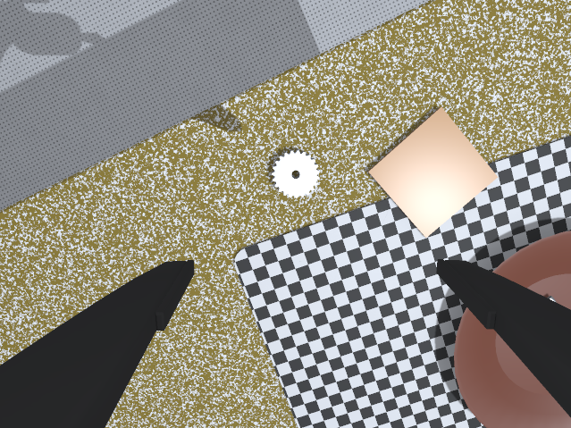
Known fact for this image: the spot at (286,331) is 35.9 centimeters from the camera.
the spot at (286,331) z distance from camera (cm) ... 35.9
